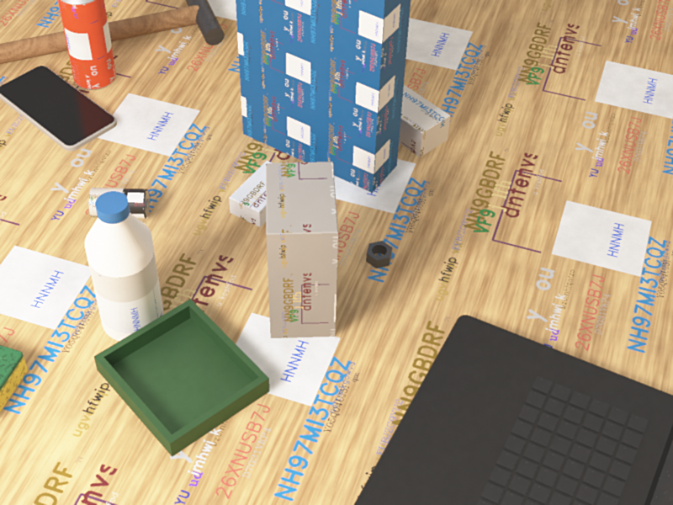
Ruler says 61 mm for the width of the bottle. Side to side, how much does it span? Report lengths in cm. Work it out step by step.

Actual size = 6.1 cm (as stated)
There's nothing to calculate: the width is 6.1 cm.
